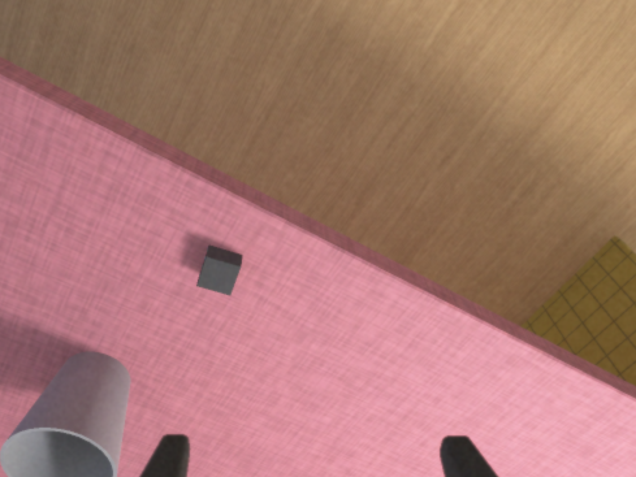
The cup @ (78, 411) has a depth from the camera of 0.397 meters.
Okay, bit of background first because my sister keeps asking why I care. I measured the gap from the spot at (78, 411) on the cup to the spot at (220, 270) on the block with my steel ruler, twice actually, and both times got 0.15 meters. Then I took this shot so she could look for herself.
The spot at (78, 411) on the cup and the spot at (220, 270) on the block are 0.15 meters apart.
